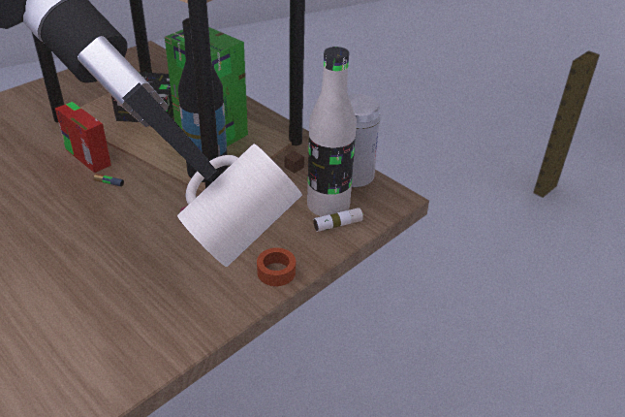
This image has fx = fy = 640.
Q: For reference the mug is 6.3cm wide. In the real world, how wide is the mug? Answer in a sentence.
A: That's given as 6.3cm.
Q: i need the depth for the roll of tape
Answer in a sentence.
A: The camera is 75.7cm from the roll of tape.
